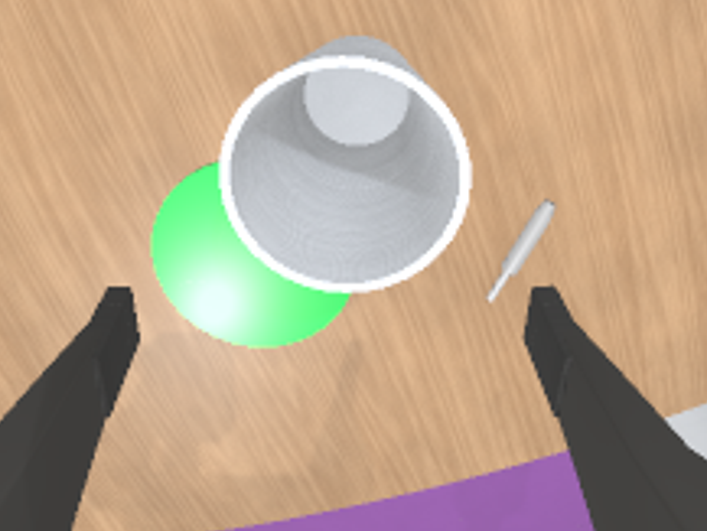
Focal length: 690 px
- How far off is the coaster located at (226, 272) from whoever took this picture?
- 32 cm
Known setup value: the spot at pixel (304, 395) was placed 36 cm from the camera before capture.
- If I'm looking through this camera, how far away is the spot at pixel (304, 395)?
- 36 cm
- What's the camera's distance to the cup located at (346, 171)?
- 27 cm
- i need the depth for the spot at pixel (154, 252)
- 32 cm
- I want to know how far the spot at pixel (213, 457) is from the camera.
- 38 cm
